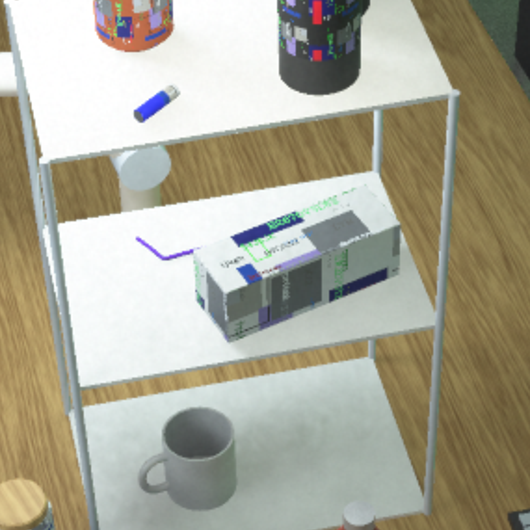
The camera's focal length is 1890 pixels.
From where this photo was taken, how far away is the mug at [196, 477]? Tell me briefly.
I'd say 2.15 metres.
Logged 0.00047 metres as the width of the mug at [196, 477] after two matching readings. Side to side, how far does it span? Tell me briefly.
It looks closer to 0.1 metres, so I'd double-check that 0.00047 metres.
